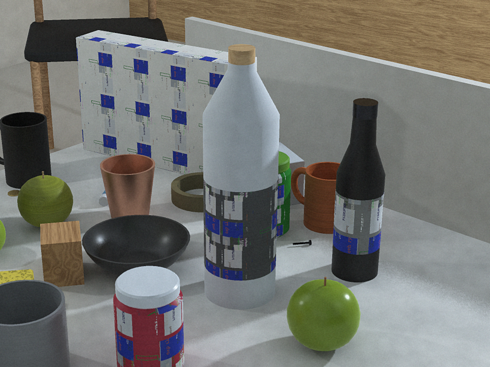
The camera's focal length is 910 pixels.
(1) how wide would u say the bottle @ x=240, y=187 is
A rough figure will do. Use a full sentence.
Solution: Width-wise, the bottle @ x=240, y=187 comes in at 9 centimeters.
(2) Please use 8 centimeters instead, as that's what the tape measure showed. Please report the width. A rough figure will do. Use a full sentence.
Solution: The bottle @ x=240, y=187 has a width of 8 centimeters.
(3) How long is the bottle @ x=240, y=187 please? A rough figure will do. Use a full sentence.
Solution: The span of the bottle @ x=240, y=187 along its longest direction is 30 centimeters.
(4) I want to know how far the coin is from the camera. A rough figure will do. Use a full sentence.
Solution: The camera is separated from the coin by 129 centimeters.
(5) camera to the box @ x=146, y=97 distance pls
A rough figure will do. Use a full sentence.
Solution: The distance between the lens and the box @ x=146, y=97 is 135 centimeters.
